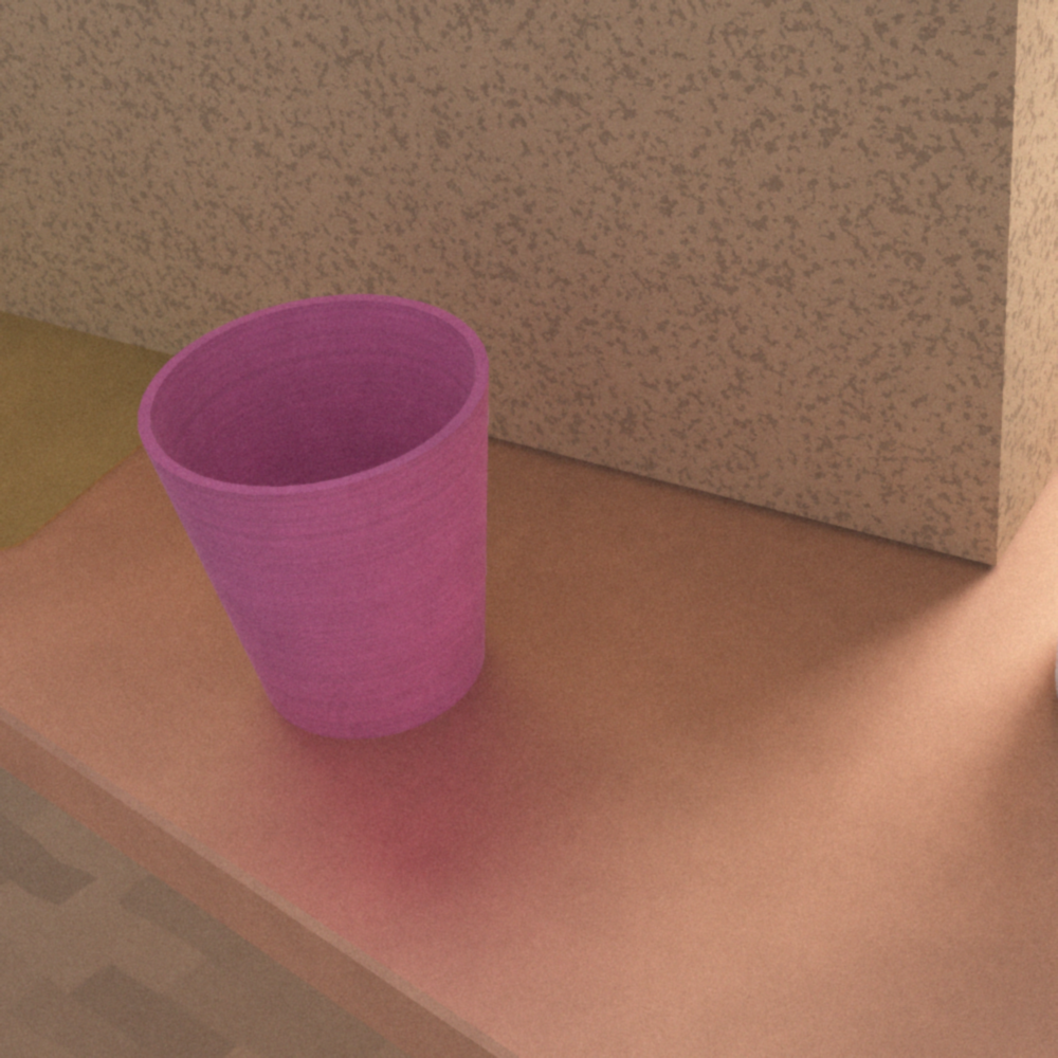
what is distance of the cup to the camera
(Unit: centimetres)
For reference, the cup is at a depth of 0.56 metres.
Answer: 56 centimetres
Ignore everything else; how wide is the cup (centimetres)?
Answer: about 9.4 centimetres
